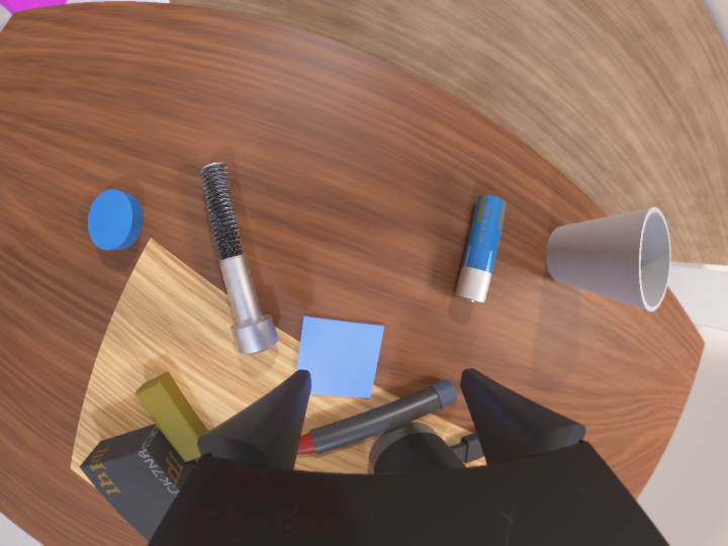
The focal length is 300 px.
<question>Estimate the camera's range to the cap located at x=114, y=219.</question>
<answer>Around 132 millimeters</answer>
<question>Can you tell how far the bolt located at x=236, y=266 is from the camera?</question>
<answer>Around 147 millimeters</answer>
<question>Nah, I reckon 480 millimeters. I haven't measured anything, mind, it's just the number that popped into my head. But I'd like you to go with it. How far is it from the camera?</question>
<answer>Around 147 millimeters</answer>
